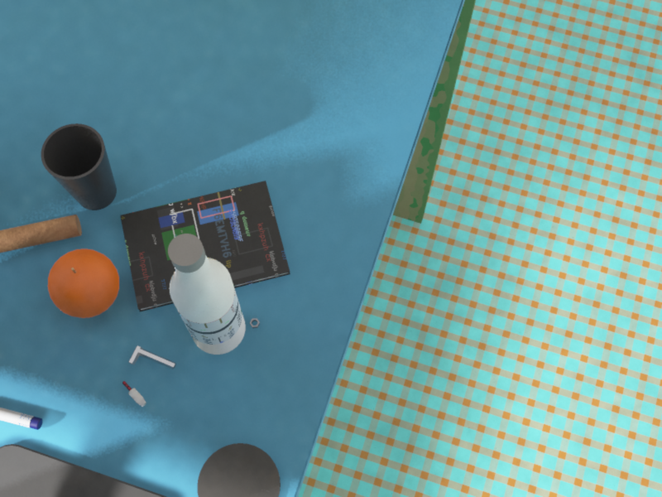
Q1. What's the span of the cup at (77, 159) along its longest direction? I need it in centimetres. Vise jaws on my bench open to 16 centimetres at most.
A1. Probably 10.3 centimetres.

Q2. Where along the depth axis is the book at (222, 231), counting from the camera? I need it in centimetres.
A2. I'd say 98.2 centimetres.

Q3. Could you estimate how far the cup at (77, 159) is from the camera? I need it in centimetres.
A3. Roughly 98 centimetres from the viewpoint.

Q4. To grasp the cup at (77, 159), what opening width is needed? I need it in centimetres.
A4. I'd put it at 6.6 centimetres.

